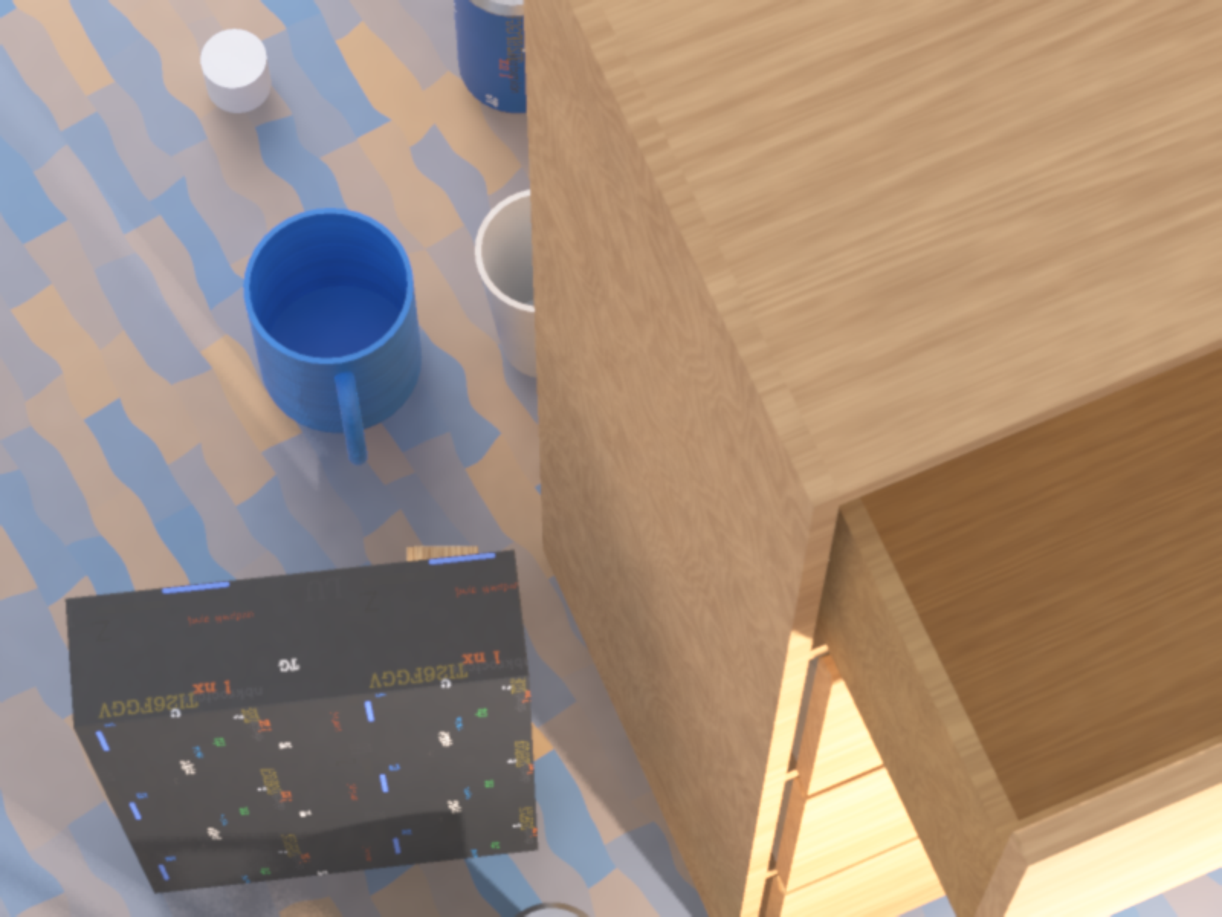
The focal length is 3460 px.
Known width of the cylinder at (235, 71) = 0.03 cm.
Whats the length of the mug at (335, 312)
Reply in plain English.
I'd say 0.13 metres.
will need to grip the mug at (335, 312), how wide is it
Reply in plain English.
0.08 metres wide.
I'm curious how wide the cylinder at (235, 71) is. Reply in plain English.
It looks closer to 0.03 metres, so I'd double-check that 0.03 cm.
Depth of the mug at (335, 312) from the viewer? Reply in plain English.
That's 1.87 metres.
